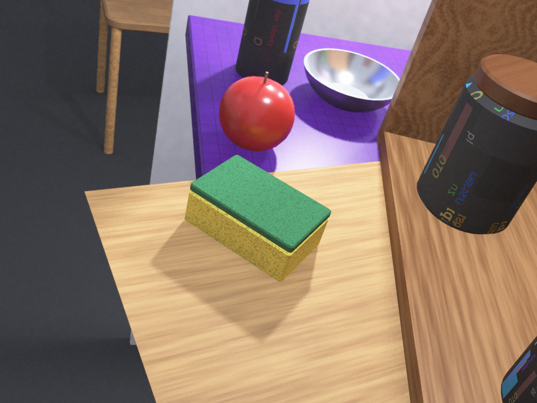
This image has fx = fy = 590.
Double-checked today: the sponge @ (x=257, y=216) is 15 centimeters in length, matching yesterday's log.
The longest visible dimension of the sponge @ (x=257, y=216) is 15 centimeters.
